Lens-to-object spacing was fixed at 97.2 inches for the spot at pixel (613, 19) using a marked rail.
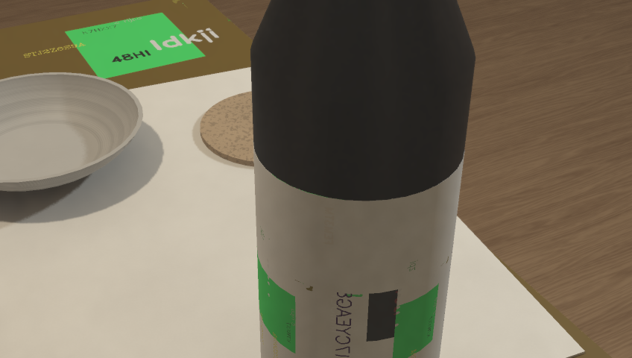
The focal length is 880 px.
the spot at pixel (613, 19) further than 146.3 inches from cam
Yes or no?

no

